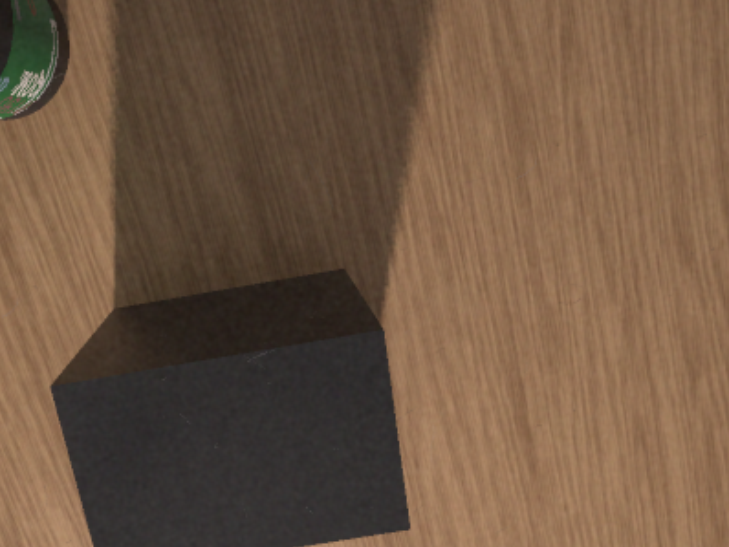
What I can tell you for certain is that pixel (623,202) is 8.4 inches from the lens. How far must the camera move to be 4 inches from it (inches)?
4.4 inches
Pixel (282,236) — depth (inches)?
roughly 7.9 inches
